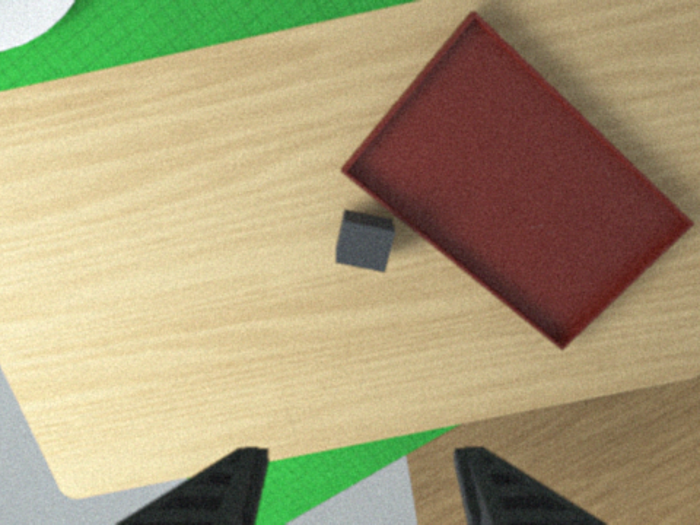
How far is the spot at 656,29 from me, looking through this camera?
0.363m
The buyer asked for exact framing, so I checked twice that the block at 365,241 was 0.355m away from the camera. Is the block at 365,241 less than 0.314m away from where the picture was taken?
No
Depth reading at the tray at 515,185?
0.368m
